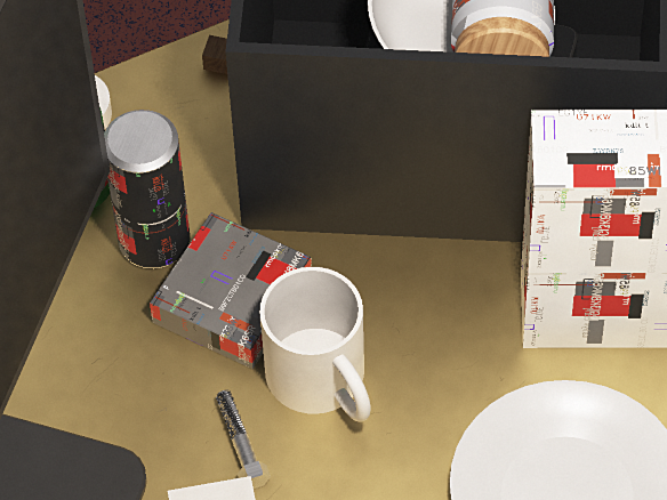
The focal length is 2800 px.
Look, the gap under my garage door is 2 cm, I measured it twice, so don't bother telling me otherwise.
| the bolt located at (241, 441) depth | 196 cm. |
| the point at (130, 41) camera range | 326 cm. |
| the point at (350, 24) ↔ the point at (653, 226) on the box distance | 39 cm. |
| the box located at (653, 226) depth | 187 cm. |
